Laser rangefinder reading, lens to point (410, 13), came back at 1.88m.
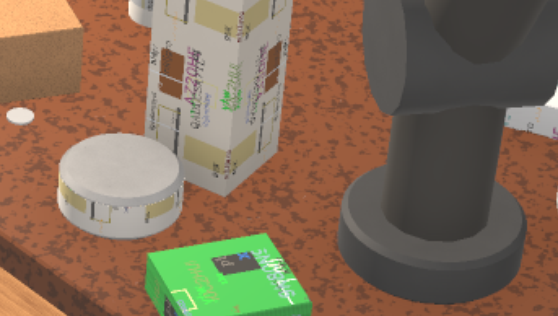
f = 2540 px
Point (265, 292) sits 1.94m from the camera.
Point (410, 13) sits 1.88m from the camera.
